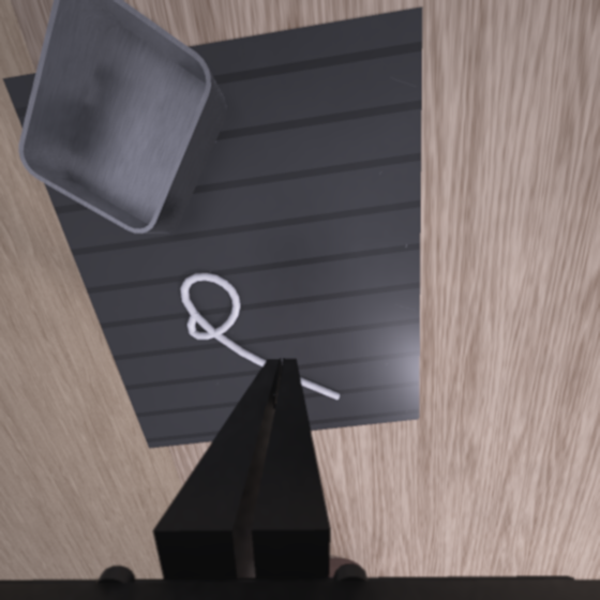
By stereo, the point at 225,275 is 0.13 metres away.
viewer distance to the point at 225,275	0.13 metres
